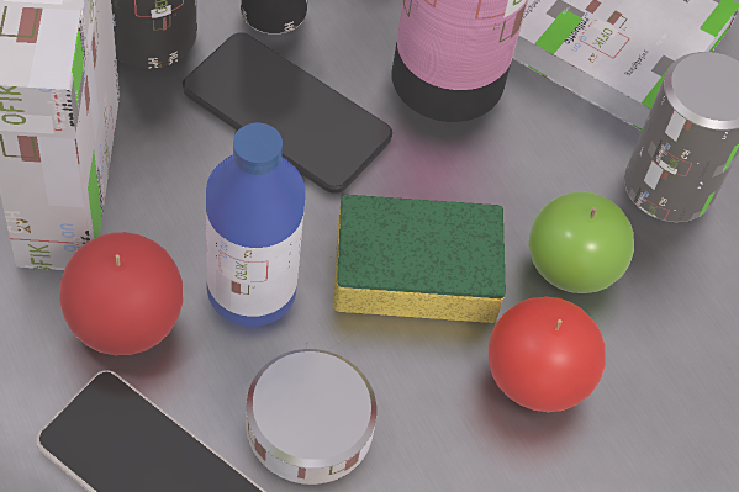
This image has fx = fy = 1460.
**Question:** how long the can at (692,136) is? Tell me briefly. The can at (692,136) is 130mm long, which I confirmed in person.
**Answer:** The span of the can at (692,136) along its longest direction is 130mm.

